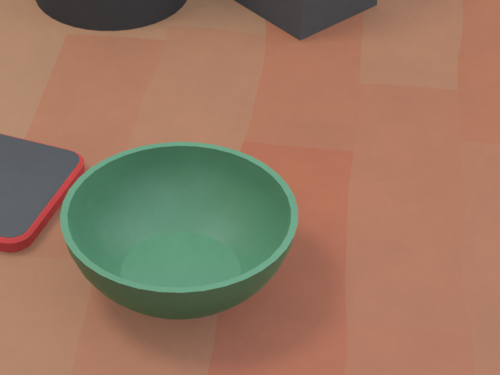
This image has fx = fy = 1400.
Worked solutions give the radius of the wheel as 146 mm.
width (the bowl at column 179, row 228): 95 mm
